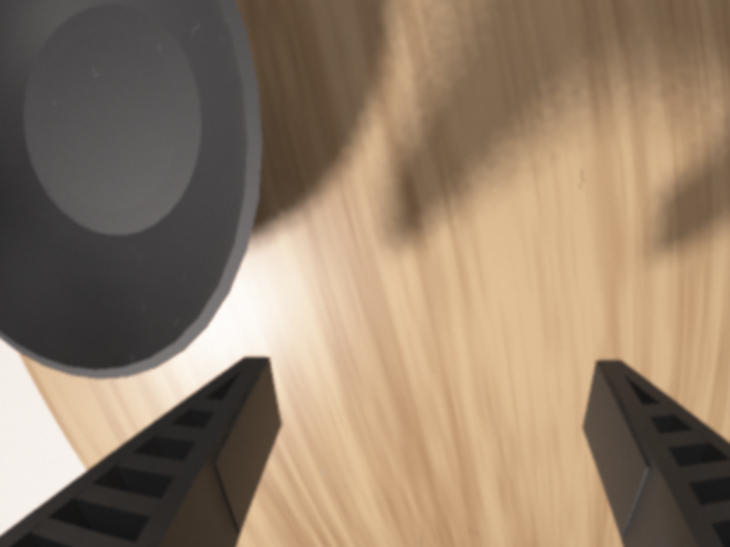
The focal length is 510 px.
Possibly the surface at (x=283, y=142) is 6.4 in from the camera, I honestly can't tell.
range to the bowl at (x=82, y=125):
5.2 in
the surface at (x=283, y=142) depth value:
5.1 in
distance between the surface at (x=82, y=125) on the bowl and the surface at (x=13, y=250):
1.8 in
